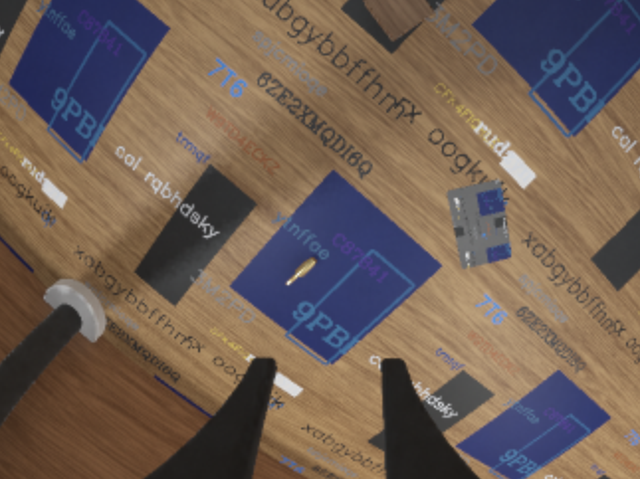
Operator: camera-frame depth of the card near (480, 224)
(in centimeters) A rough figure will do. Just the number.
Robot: 43
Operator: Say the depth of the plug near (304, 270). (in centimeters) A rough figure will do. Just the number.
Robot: 46
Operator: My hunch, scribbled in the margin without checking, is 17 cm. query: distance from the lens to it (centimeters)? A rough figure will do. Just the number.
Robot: 46
